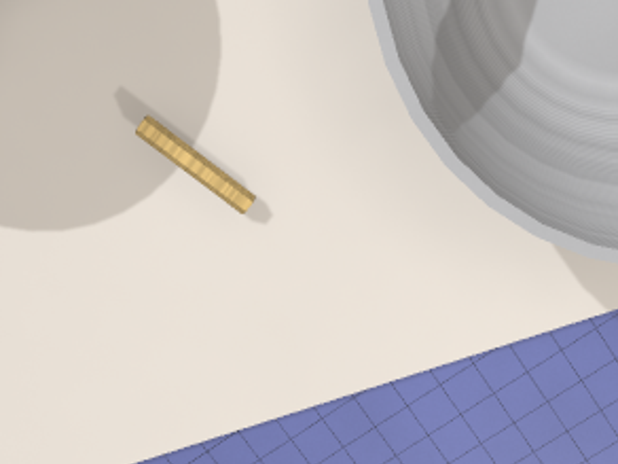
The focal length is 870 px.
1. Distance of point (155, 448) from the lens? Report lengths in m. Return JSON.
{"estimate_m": 0.243}
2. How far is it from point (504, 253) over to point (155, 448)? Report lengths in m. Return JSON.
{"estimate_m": 0.112}
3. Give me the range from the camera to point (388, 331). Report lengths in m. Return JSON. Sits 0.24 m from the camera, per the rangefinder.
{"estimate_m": 0.24}
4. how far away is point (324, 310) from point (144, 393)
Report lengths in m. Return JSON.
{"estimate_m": 0.055}
